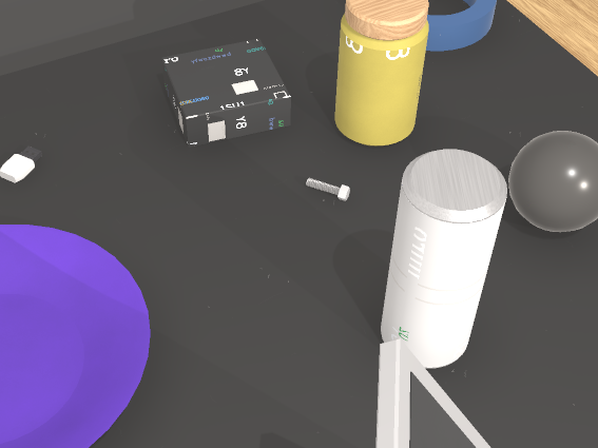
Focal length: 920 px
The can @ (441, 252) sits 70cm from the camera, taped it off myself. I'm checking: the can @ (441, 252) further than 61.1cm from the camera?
yes

